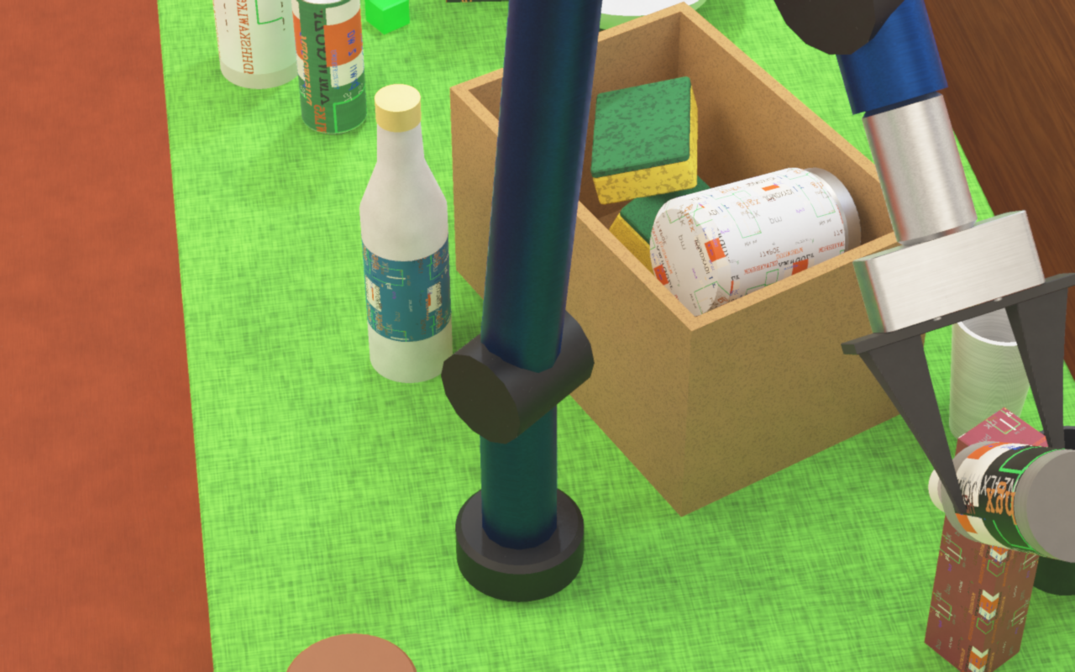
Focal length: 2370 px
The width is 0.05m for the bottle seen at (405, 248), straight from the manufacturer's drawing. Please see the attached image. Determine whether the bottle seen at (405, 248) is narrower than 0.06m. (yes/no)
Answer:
yes
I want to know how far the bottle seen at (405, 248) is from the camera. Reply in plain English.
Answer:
1.36m from the camera.
